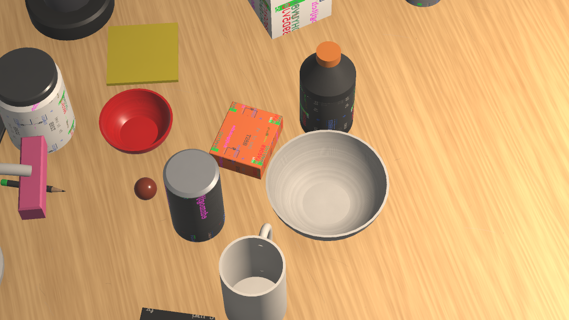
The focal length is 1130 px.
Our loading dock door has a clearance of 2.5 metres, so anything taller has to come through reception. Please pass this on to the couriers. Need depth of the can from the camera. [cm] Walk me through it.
Physical span ≈ 6.4 cm
Edge pixels: (167, 200), (221, 191)
Span in pixels = √((221 − 167)² + (200 − 191)²) = 55 px
Depth = focal length × physical span ÷ span in pixels = 1130 × 6.4 ÷ 55 = 131.5 cm
